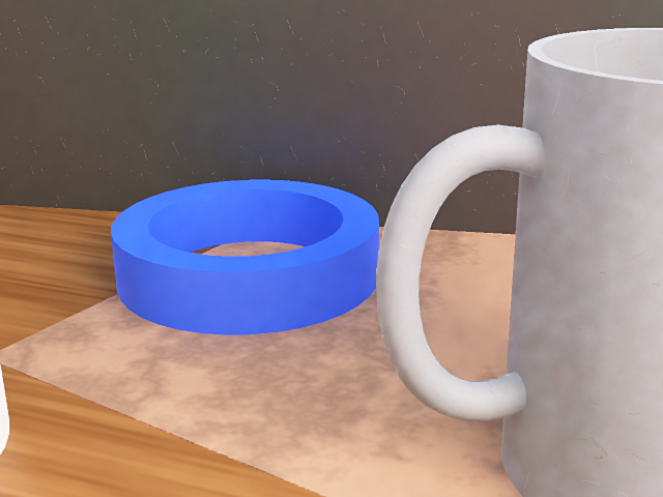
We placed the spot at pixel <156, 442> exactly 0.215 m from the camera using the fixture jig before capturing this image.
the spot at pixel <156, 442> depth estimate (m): 0.215
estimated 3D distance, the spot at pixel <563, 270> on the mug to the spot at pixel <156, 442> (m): 0.103
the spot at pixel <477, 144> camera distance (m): 0.166
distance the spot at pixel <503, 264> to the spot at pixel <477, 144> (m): 0.15
